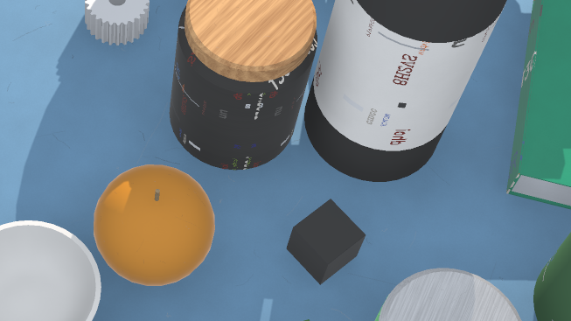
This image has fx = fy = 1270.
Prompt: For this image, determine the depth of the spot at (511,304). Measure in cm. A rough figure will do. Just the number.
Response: 74

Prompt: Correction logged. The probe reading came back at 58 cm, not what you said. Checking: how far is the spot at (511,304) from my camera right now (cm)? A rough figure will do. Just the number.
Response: 58

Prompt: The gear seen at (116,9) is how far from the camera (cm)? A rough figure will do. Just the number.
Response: 64

